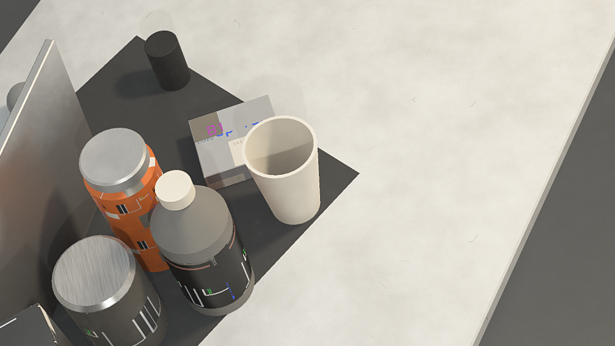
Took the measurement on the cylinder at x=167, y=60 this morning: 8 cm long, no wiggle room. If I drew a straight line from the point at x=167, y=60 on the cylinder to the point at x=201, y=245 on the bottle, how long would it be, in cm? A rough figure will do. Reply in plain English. Measured point to point, the point at x=167, y=60 on the cylinder and the point at x=201, y=245 on the bottle are 35 cm apart.
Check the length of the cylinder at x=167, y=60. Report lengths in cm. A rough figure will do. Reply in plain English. The longest visible dimension of the cylinder at x=167, y=60 is 8 cm.
